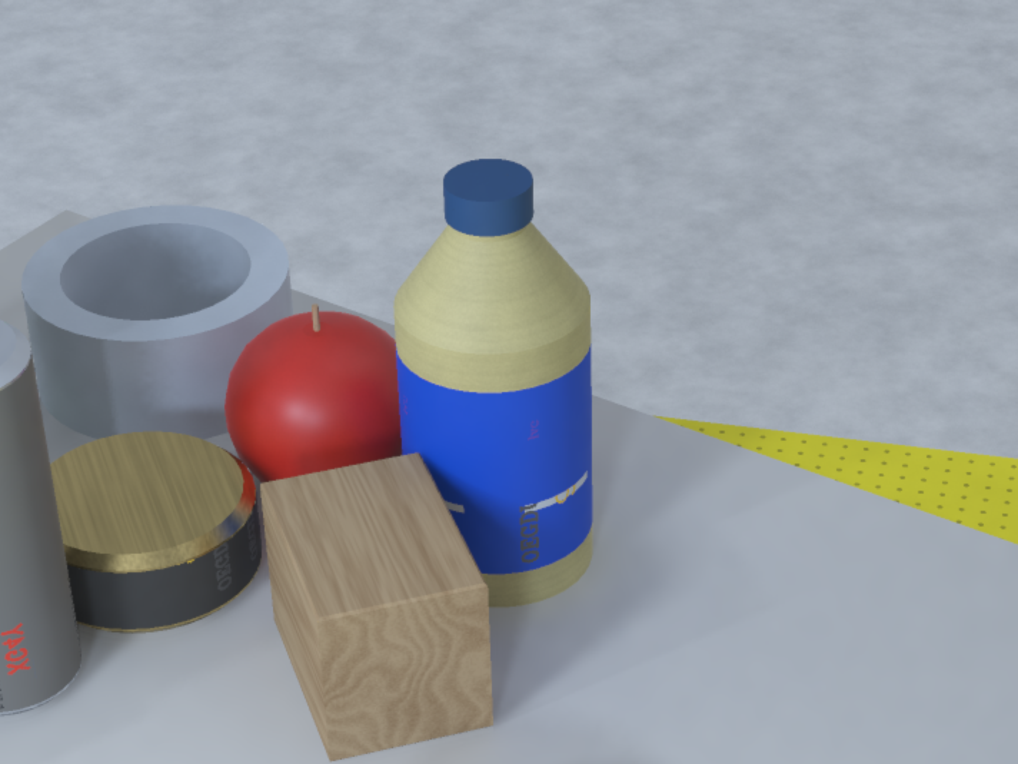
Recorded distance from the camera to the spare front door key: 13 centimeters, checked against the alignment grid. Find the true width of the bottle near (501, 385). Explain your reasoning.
Depth: about 88.4 cm
Edges: (399, 386), (590, 380)
Apparent span = sqrt((590 - 399)^2 + (386 - 380)^2) = 191 px
Focal length: about 2570 px
Real span = depth * apparent span / focal length = 88.4 * 191 / 2570 = 6.6 cm
